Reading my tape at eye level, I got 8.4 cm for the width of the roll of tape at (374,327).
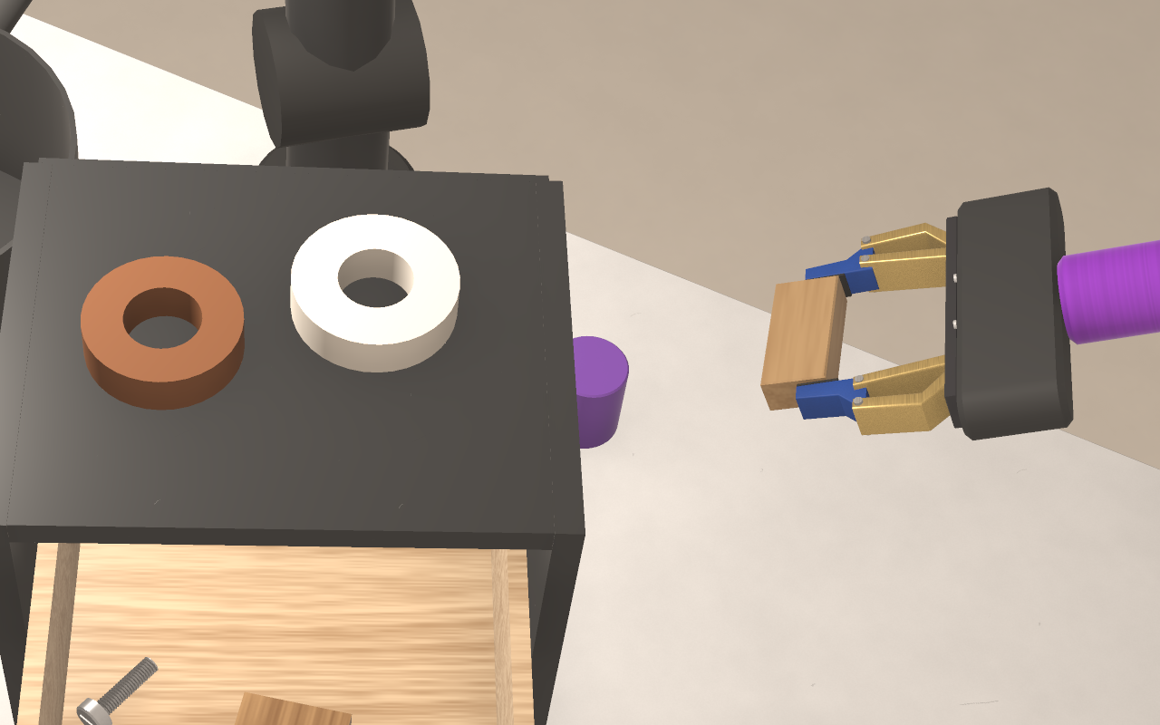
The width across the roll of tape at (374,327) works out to 8.4 cm.
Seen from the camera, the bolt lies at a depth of 107.9 cm.
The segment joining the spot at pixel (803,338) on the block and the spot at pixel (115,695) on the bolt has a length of 47.1 cm.
